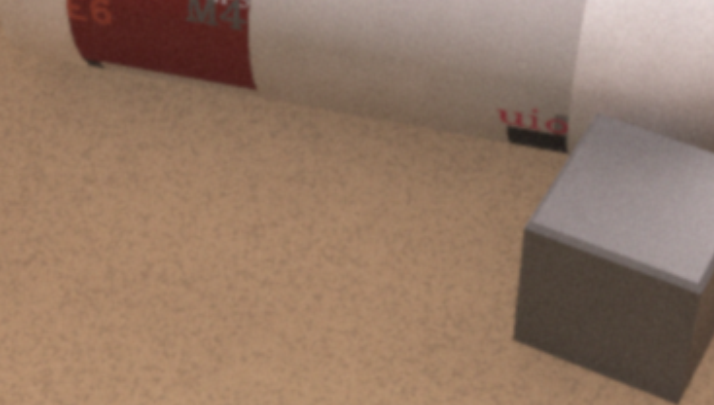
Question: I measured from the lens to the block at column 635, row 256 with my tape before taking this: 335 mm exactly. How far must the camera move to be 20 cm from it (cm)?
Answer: 13.5 cm

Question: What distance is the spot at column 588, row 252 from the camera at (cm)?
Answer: approx. 33.7 cm

